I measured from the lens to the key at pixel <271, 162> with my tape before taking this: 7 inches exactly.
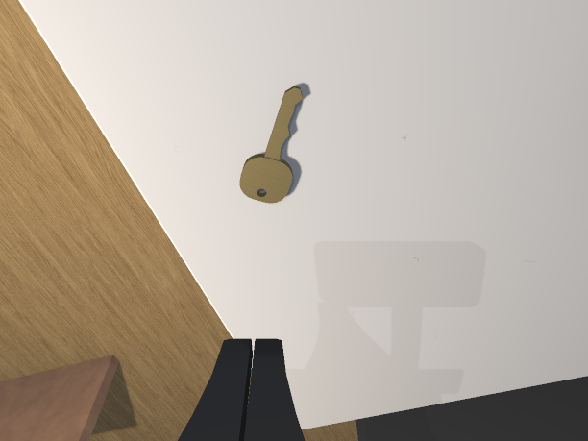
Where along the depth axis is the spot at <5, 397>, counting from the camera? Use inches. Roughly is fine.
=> Depth: 51 inches.
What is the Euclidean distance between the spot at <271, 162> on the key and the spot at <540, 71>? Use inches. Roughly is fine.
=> I get 4 inches.
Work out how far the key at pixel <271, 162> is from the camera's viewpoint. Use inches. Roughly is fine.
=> It's 7 inches.
